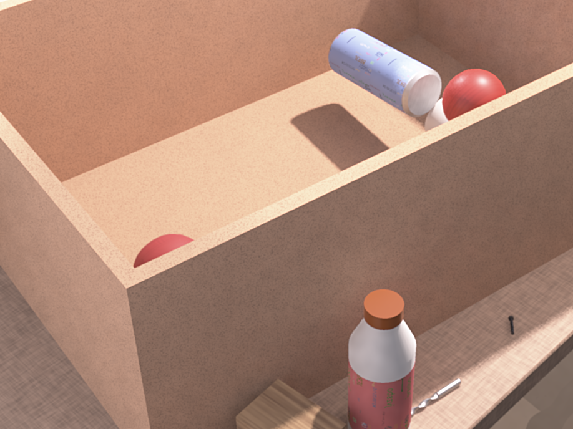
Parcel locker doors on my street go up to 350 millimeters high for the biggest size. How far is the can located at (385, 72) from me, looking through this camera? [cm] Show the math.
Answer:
Physical span ≈ 5.1 cm
Endpoints: (372, 93), (396, 50)
Apparent span = sqrt((396 - 372)^2 + (93 - 50)^2) = 49 px
Focal length ≈ 1120 px
Distance = focal length * physical span / apparent span = 1120 * 5.1 / 49 = 116.6 cm
